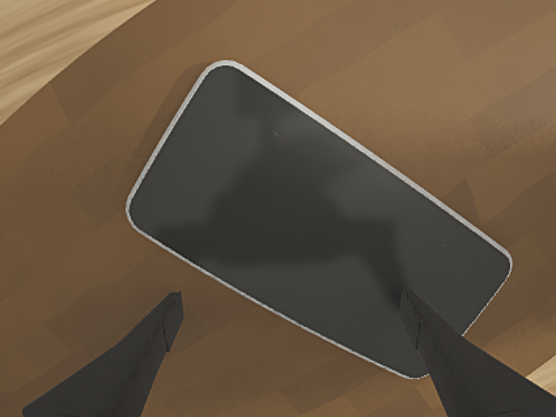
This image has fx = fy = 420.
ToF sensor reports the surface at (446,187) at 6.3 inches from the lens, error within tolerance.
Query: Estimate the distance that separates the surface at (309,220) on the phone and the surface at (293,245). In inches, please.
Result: 0.4 inches
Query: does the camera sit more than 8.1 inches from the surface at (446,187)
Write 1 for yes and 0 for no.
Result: 0
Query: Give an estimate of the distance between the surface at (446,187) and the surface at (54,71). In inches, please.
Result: 6.5 inches
